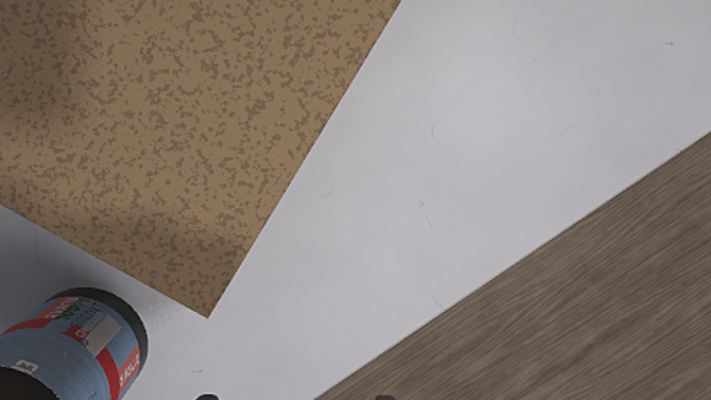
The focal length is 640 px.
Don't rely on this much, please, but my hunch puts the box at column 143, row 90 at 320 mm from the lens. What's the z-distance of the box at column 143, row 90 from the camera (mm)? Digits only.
266
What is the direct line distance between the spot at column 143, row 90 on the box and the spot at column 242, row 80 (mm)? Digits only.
41
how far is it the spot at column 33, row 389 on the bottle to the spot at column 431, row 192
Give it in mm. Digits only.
204
